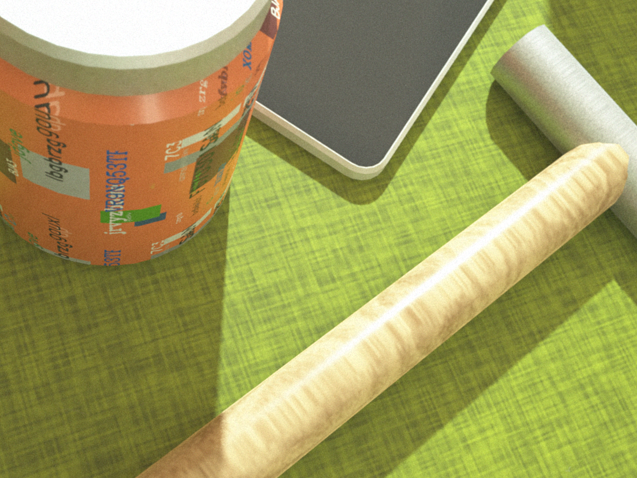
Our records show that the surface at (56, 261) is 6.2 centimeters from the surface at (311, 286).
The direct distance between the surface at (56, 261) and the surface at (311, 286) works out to 6.2 centimeters.
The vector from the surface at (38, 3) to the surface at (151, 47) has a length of 1.9 centimeters.
